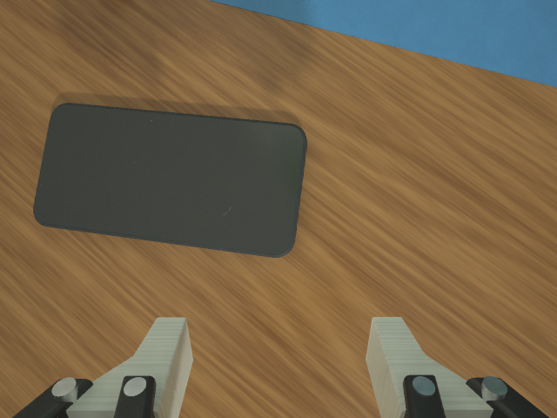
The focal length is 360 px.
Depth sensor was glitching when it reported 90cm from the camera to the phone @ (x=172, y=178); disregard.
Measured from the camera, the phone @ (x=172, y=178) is 19.8cm away.
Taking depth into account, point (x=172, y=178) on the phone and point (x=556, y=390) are 22.3cm apart.
